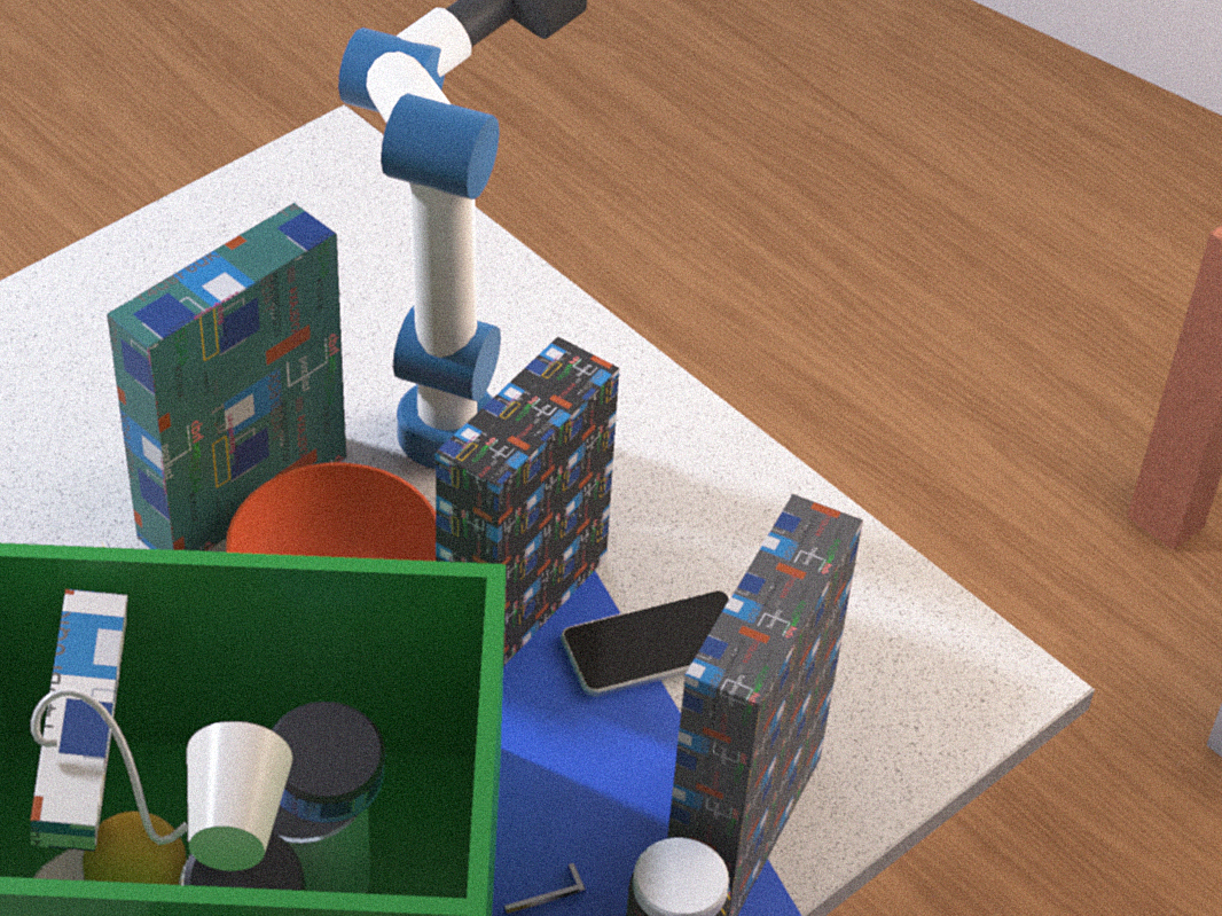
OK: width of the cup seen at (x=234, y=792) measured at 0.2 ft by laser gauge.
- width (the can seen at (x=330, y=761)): 0.2 ft
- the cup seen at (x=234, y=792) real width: 0.2 ft
